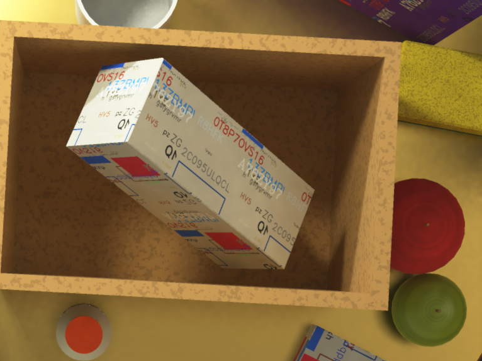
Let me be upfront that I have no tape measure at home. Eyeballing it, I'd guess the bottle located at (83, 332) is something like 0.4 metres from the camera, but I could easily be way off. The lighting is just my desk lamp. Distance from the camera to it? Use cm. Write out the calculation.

Physical size: about 4.5 cm
Opposite edges: (56, 332), (111, 332)
Size in pixels = 111 - 56 = 55 px
Focal length: about 1600 px
Distance from the camera = focal length * physical size / size in pixels = 1600 * 4.5 / 55 = 130.9 cm
